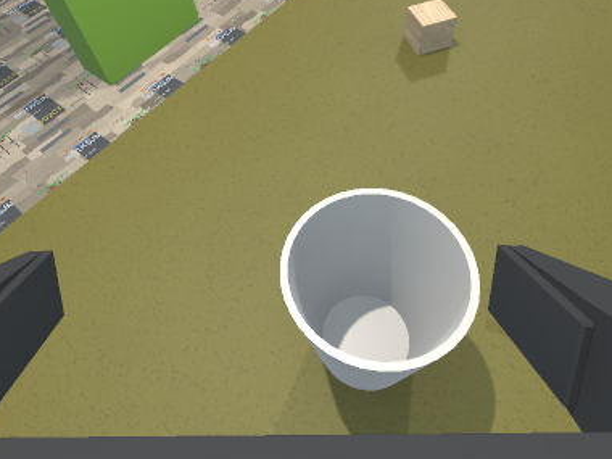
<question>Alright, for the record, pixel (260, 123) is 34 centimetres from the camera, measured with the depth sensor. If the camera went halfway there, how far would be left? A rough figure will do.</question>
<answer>17 centimetres</answer>
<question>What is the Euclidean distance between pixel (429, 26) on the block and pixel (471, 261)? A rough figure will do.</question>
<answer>24 centimetres</answer>
